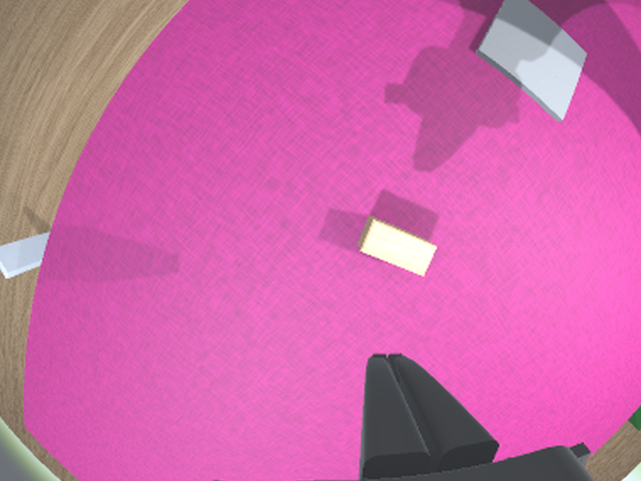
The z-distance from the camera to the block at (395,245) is 217 mm.
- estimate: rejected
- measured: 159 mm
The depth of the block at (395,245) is 159 mm.
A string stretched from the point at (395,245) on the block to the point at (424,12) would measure 160 mm.
